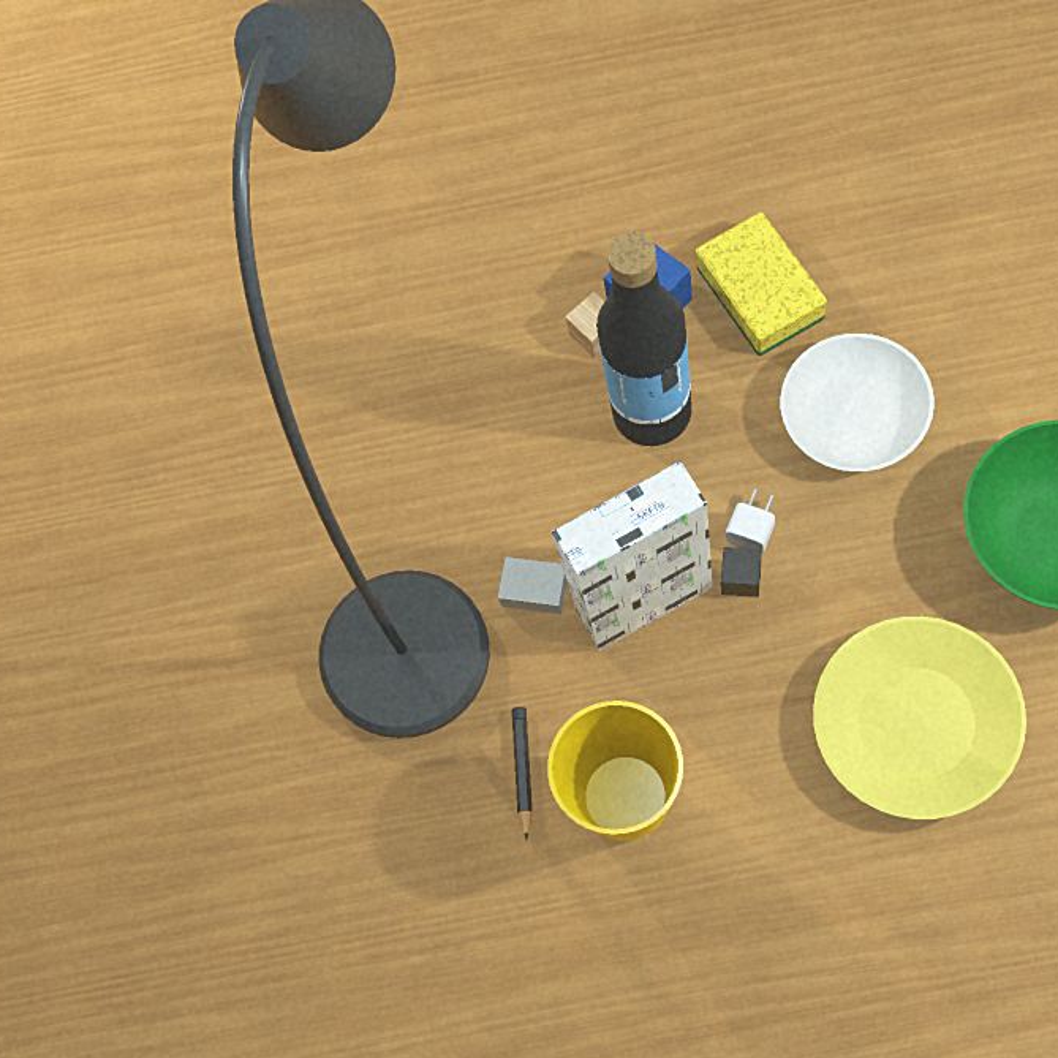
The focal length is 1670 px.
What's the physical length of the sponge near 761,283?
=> 3.8 inches
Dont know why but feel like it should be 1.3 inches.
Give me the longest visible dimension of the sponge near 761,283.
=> 3.8 inches
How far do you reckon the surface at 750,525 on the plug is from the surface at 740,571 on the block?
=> 1.4 inches
